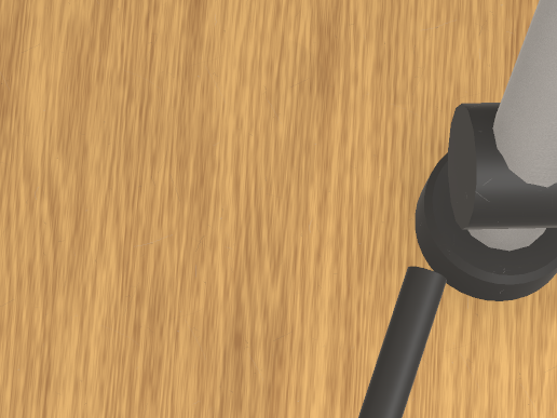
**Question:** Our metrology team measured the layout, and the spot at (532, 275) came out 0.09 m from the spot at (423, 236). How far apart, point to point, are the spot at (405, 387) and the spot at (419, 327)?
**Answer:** 0.04 m.

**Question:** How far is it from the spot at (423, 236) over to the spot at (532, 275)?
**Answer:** 0.09 m.

